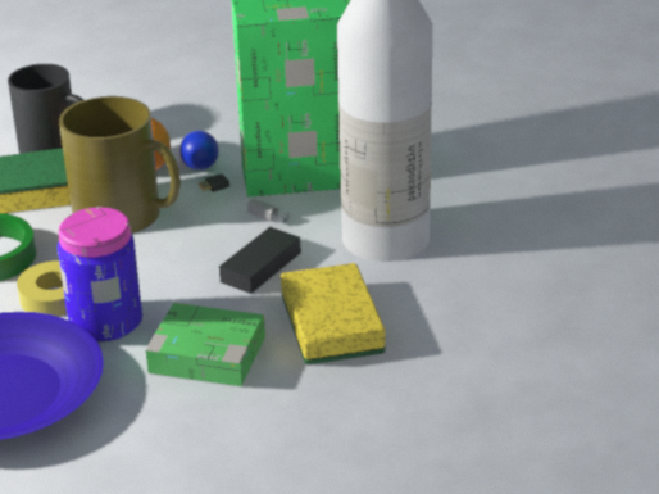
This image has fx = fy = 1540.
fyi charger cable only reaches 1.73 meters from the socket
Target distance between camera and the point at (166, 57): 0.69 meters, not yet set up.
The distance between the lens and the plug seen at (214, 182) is 1.63 meters.
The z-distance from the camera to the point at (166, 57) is 1.9 meters.
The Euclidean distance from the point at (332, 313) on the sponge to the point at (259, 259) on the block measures 0.12 meters.
